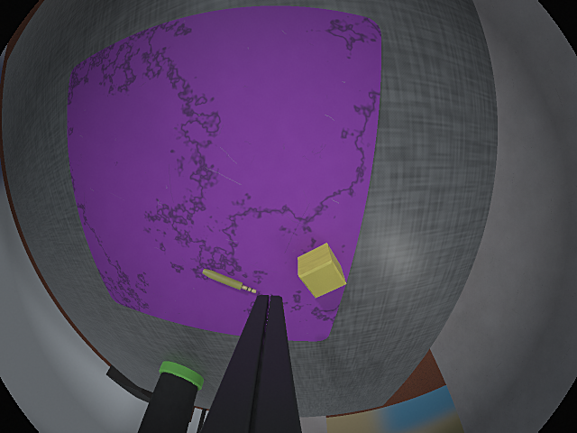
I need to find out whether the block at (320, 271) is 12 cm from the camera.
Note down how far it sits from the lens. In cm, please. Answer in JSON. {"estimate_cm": 13.5}
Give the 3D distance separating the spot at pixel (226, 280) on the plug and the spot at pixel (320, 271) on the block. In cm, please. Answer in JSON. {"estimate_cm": 8.3}
